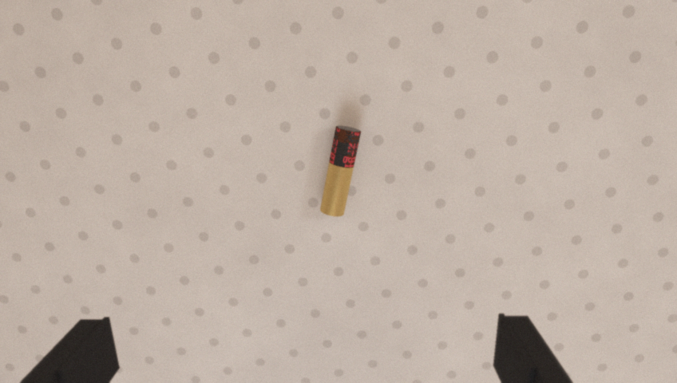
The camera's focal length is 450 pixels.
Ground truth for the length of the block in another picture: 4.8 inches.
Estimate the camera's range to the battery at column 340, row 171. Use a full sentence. The camera is separated from the battery at column 340, row 171 by 9.7 inches.
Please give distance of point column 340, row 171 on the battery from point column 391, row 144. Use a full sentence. Going straight from point column 340, row 171 on the battery to point column 391, row 144 covers 1.4 inches.
